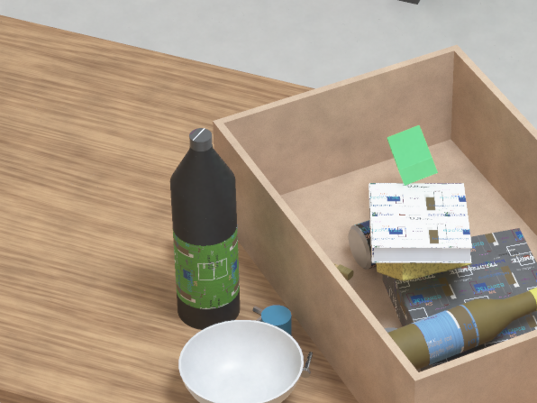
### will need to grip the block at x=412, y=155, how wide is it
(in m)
Approx. 0.05 metres

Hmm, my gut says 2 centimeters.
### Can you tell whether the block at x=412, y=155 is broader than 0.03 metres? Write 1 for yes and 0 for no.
1

